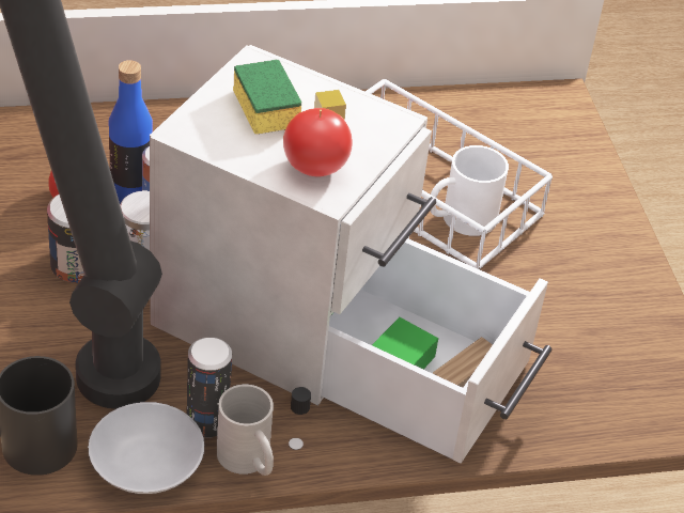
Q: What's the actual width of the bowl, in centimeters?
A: 14 centimeters
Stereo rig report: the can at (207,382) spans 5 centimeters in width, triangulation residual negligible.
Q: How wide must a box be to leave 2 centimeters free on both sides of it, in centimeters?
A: 9 centimeters
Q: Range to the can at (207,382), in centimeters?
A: 183 centimeters
